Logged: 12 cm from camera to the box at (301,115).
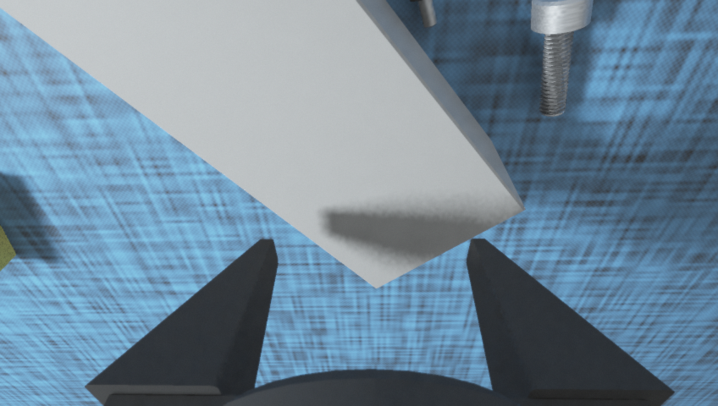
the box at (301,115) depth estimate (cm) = 12
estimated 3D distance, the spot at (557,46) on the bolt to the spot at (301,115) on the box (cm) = 10
